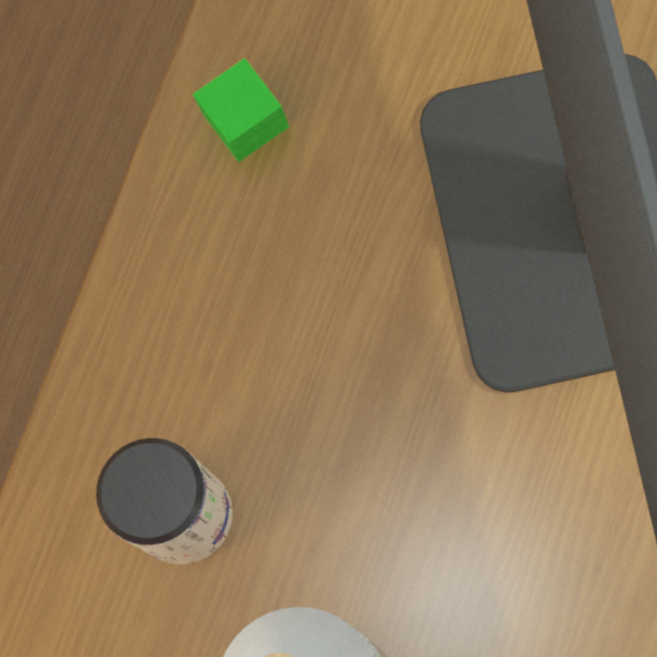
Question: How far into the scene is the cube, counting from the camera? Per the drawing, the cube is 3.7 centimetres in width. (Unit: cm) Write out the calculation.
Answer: True size = 3.7 cm (as stated)
Edges: (214, 129), (269, 90)
Size in the image = sqrt((269 - 214)^2 + (129 - 90)^2) = 67 px
Focal length: about 1920 px
Distance from the camera = focal length * true size / size in the image = 1920 * 3.7 / 67 = 106.0 cm
